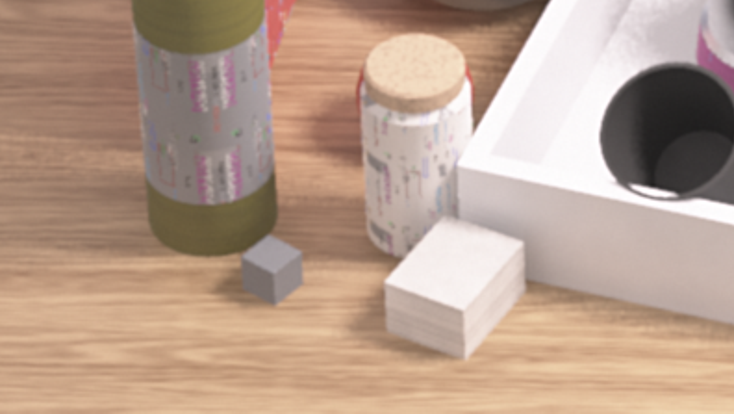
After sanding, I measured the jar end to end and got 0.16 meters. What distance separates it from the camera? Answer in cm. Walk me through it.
Real span ≈ 16.0 cm (from the question)
Endpoints: (412, 34), (422, 238)
Apparent span = √((422 − 412)² + (238 − 34)²) = 204 px
Focal length ≈ 6510 px
Distance = focal length × real span ÷ apparent span = 6510 × 16.0 ÷ 204 = 510.6 cm
